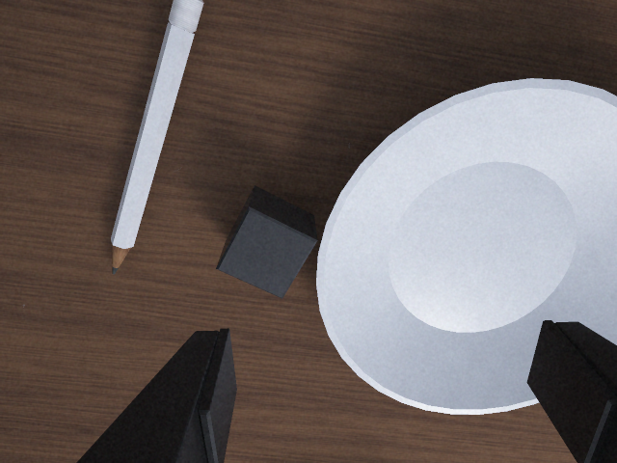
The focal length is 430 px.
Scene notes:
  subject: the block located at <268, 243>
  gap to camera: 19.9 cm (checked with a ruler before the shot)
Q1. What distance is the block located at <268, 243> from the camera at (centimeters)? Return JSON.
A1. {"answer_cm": 19.9}

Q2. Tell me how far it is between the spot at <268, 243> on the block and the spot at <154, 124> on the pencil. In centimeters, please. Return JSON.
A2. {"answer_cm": 7.7}

